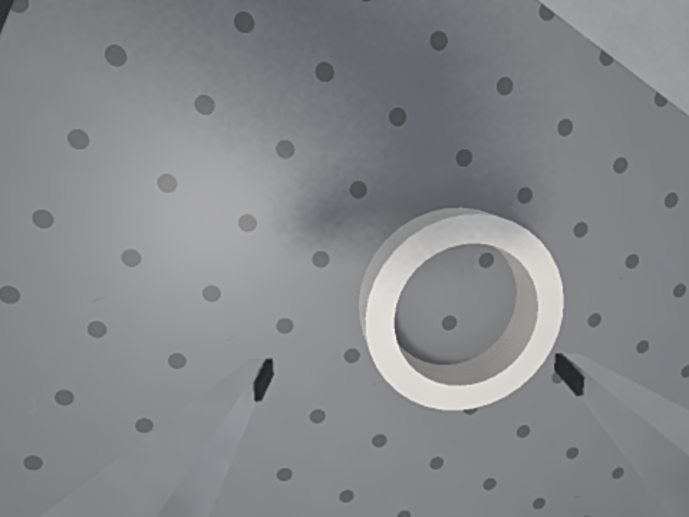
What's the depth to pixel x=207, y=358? 24.3 centimeters.
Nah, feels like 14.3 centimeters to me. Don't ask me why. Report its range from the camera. 24.3 centimeters.
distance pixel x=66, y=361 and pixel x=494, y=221 22 centimeters.
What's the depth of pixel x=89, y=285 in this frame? 22.8 centimeters.
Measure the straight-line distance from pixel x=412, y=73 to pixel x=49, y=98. 16.2 centimeters.
